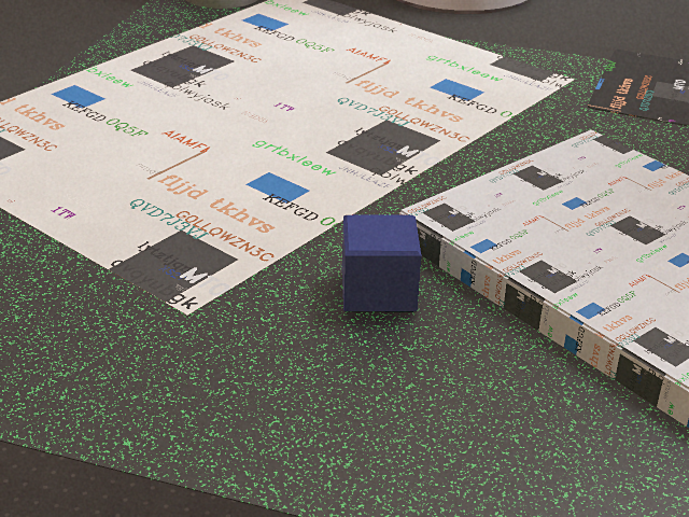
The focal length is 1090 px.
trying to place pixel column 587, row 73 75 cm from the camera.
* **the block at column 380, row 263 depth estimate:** 41.4 cm.
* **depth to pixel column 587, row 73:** 62.3 cm.
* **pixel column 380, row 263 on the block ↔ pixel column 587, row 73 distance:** 26.6 cm.
